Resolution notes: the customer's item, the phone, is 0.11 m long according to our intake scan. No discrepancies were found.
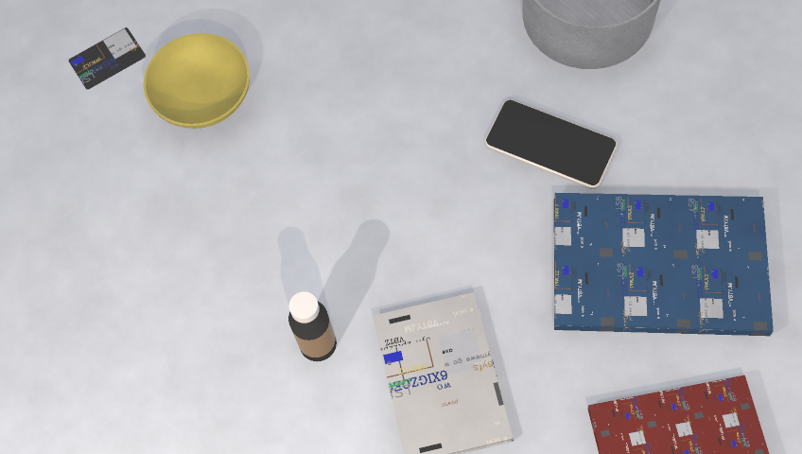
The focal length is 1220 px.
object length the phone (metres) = 0.11
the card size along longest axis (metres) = 0.06
